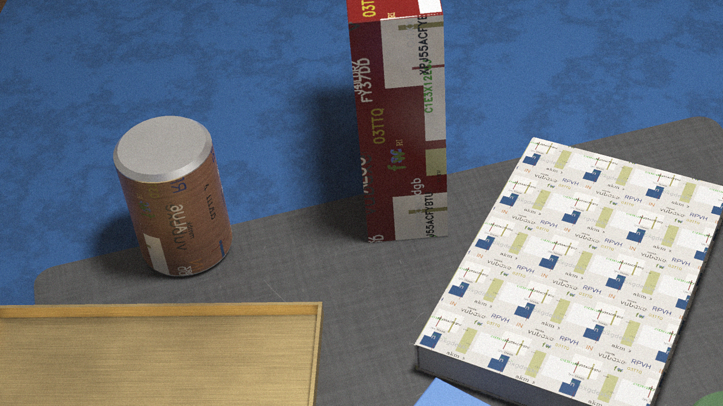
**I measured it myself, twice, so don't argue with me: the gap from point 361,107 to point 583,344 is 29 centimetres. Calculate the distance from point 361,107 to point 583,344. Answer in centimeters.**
29 centimetres

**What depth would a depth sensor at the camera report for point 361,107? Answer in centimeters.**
The depth is 100 centimetres.

